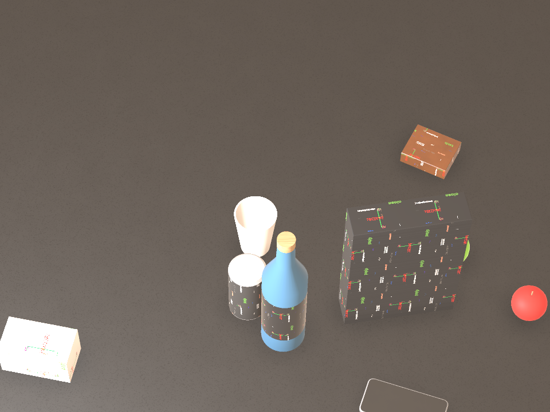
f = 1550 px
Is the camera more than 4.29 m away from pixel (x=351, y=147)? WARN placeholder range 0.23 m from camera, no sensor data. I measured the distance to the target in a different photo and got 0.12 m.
no
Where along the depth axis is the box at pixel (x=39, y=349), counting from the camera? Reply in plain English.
Somewhere near 2.59 m.
